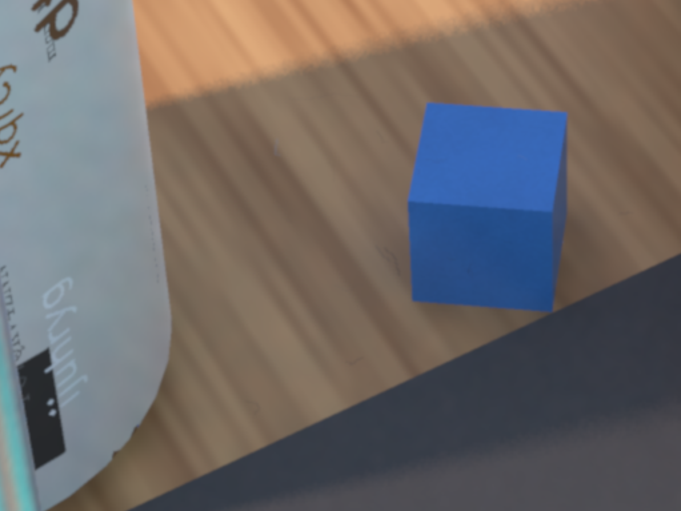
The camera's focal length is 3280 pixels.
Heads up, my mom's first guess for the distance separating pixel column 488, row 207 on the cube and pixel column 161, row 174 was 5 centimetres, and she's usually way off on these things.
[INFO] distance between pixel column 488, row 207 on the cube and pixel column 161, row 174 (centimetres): 7
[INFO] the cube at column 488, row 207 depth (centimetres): 49
